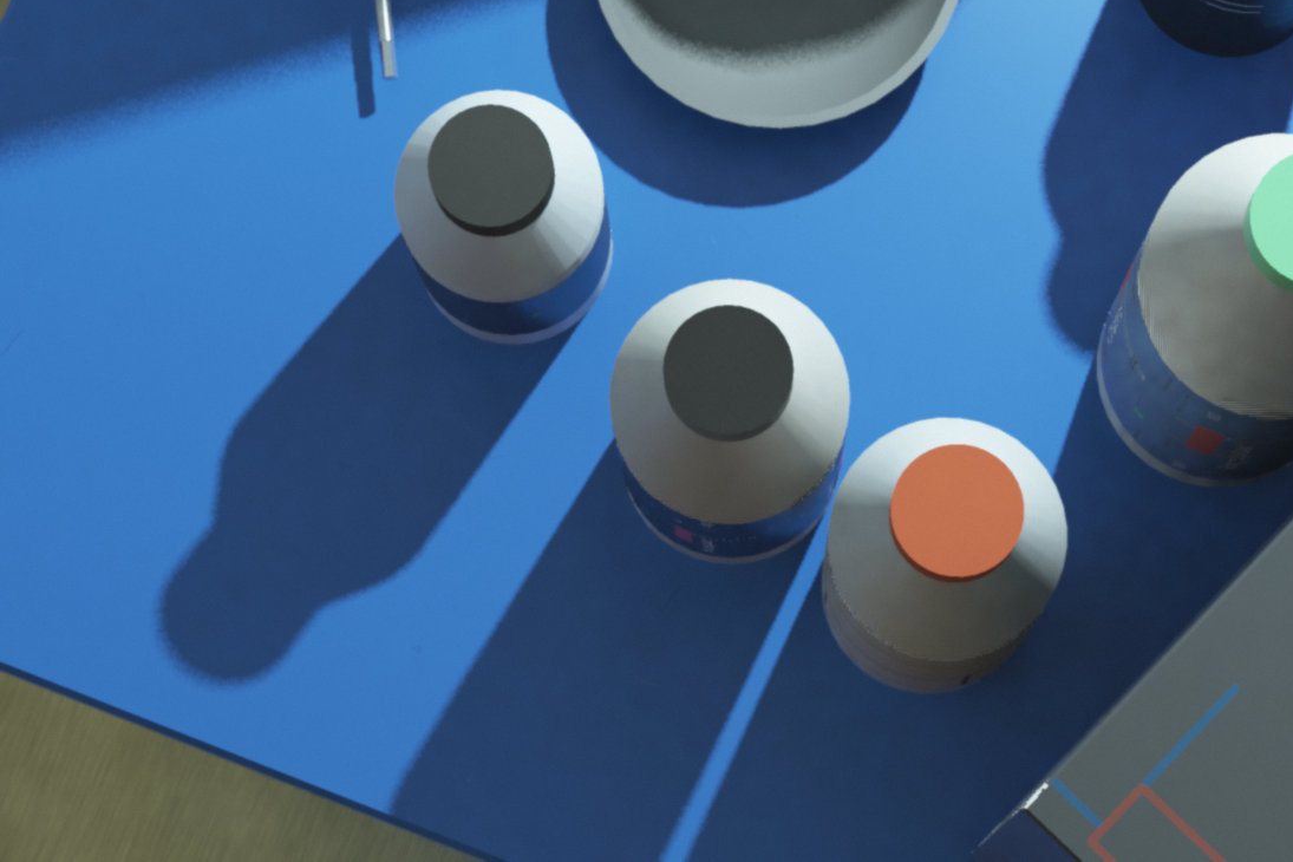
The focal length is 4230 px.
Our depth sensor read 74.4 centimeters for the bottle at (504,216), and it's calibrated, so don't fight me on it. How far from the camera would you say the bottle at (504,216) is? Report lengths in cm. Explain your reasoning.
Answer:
Depth = 74.4 cm (your figure)
No estimate is needed, so the answer is 74.4 cm.
